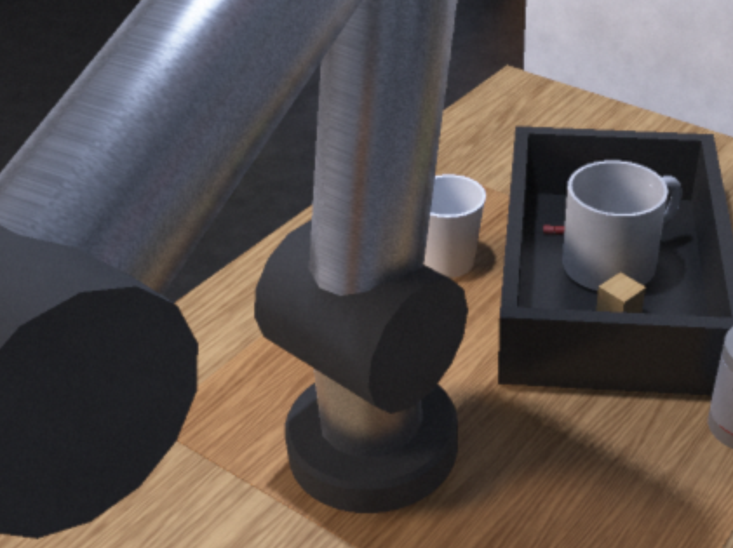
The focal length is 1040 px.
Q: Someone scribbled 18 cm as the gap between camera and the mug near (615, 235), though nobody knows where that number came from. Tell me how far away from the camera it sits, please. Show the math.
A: Real span ≈ 8.4 cm
Opposite edges: (567, 222), (660, 229)
Span in pixels = sqrt((660 - 567)^2 + (229 - 222)^2) = 93 px
Depth = focal length * real span / span in pixels = 1040 * 8.4 / 93 = 93.9 cm
